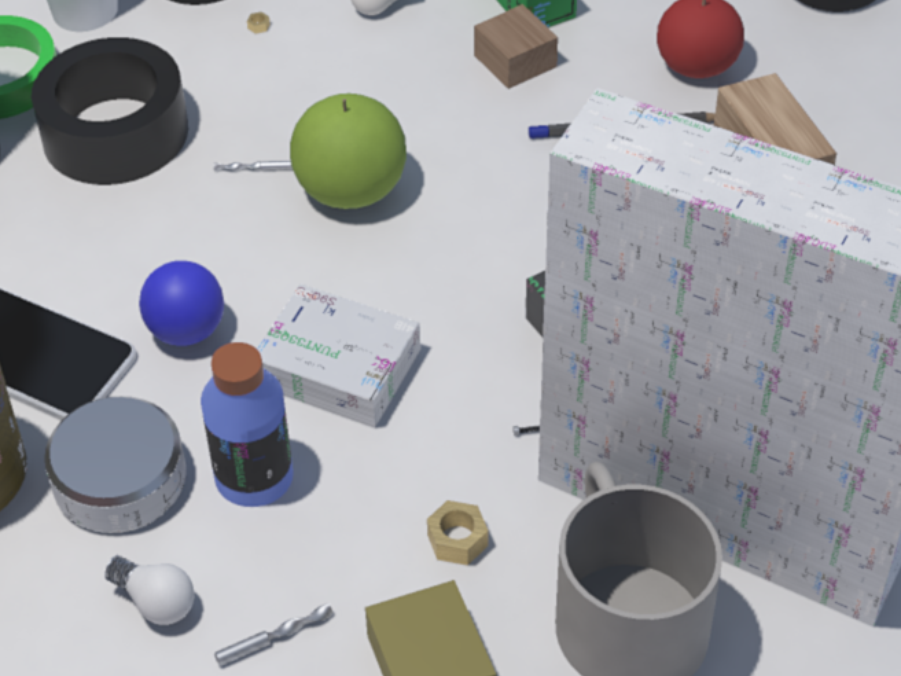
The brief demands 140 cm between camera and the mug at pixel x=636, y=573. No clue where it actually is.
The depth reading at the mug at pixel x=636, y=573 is 104.5 cm.
